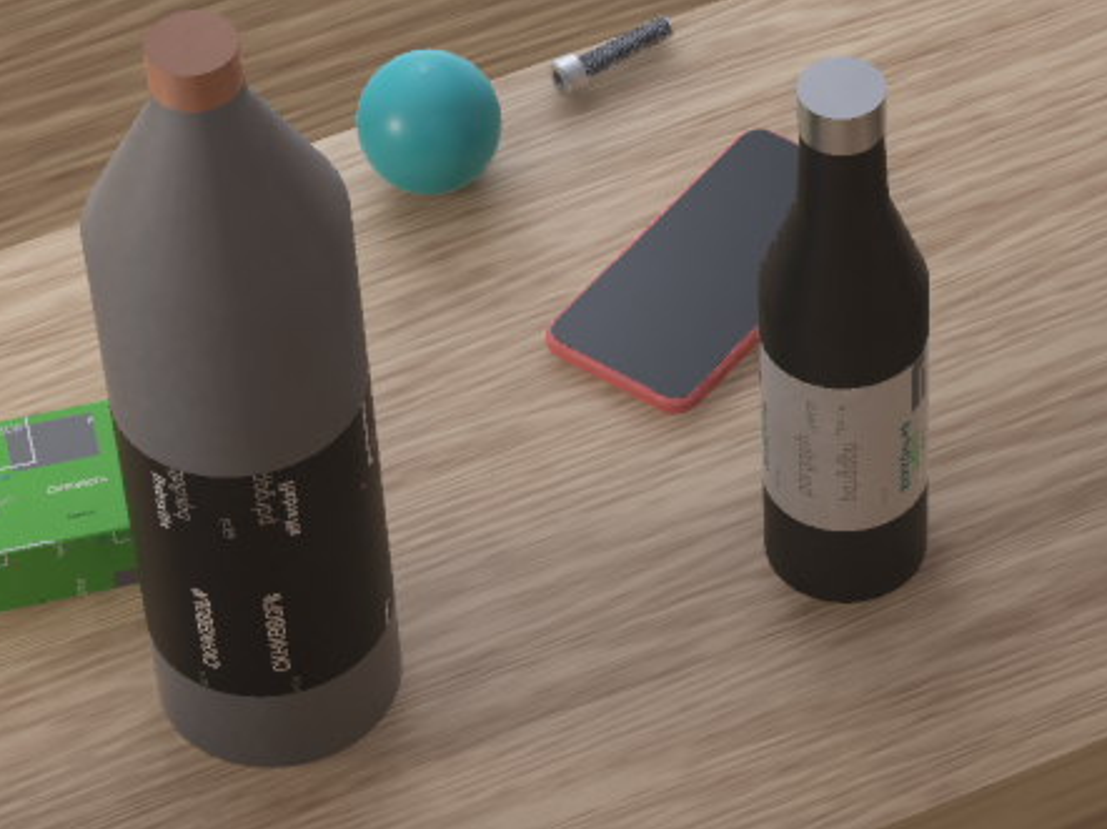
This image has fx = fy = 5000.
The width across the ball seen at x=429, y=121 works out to 0.05 m.
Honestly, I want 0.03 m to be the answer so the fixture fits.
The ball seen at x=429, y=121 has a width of 0.05 m.
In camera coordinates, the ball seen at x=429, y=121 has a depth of 1.92 m.
